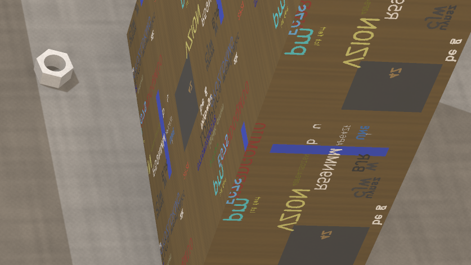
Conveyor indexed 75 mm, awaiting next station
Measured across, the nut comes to 15 mm.
